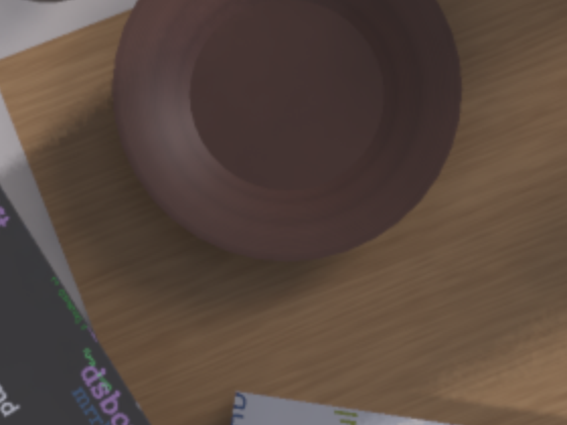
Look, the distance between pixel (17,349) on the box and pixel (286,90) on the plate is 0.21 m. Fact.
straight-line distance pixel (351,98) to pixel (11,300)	0.21 m
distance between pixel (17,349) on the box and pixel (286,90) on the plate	0.21 m
